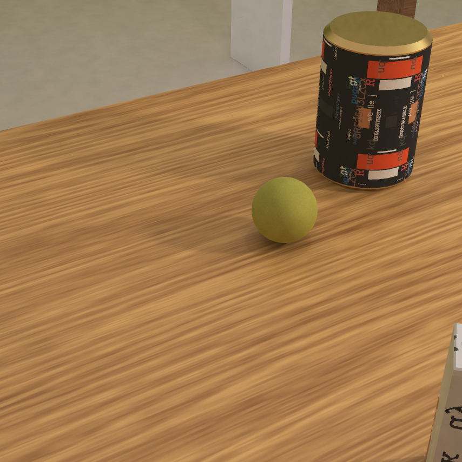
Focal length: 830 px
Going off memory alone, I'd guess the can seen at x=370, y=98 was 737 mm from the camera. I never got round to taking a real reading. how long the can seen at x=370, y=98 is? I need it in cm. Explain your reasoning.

Depth ~ 59.0 cm
Opposite edges: (365, 190), (379, 11)
Apparent span = sqrt((379 - 365)**2 + (190 - 11)**2) = 180 px
Physical span = depth * apparent span / focal length = 59.0 * 180 / 830 = 12.8 cm
